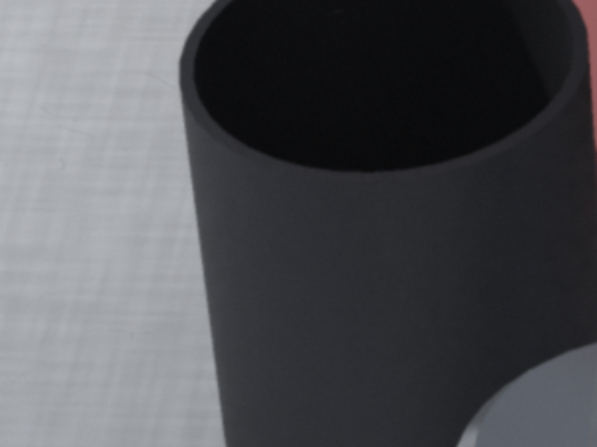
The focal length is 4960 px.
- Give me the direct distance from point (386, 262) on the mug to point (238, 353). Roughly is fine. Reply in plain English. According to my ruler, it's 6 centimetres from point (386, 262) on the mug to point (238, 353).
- It comes to 6 centimetres.
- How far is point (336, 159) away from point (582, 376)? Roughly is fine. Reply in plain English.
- I get 20 centimetres.
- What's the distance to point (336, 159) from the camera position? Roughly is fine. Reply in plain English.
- Depth: 123 centimetres.
